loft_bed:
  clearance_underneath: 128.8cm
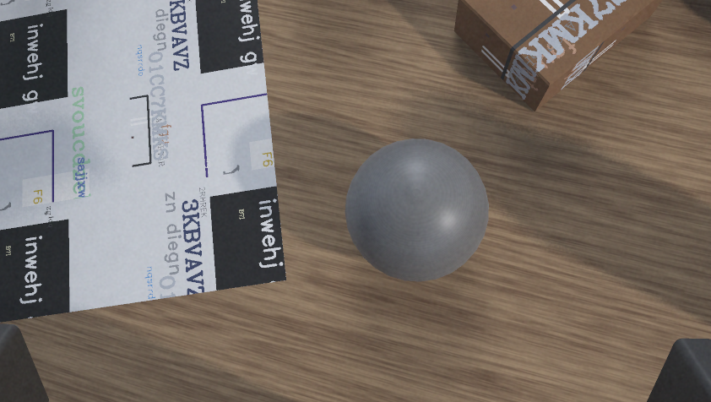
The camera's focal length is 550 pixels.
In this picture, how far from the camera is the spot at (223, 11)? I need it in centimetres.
~28.3cm.
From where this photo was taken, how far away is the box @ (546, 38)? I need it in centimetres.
~23.1cm.
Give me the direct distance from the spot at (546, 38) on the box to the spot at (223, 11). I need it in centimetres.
~16cm.
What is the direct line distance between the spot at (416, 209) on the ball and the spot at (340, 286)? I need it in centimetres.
~6.9cm.
